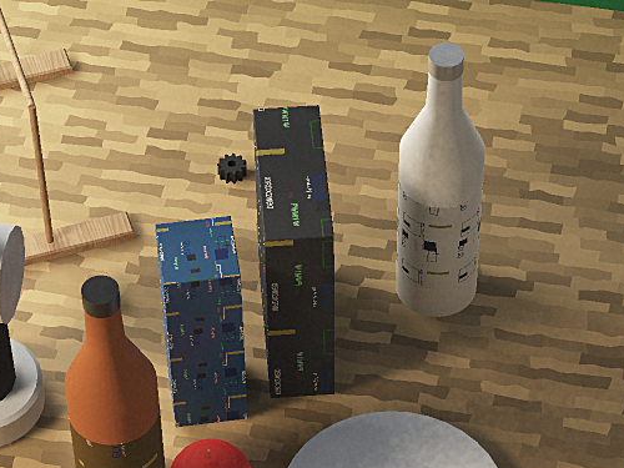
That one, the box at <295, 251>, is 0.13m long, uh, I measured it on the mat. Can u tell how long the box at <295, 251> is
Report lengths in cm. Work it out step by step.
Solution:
Physical span = 13.0 cm (given)
No estimate is needed, so the answer is 13.0 cm.
